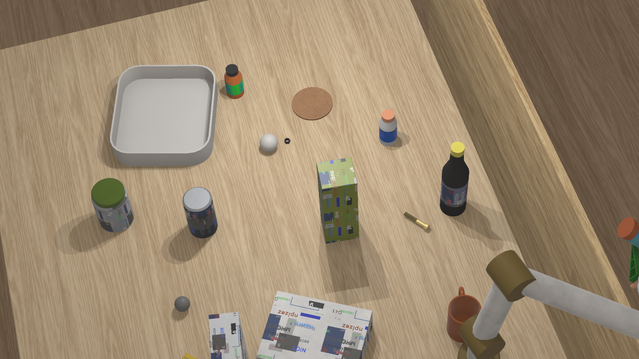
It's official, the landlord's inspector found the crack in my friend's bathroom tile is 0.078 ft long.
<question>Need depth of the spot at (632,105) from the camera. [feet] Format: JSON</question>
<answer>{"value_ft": 13.1}</answer>
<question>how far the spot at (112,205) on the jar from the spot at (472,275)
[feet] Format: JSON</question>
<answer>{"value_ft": 2.7}</answer>
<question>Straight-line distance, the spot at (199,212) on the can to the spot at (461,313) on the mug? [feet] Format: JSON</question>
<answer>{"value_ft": 2}</answer>
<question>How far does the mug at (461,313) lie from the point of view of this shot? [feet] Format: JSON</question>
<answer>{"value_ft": 8.8}</answer>
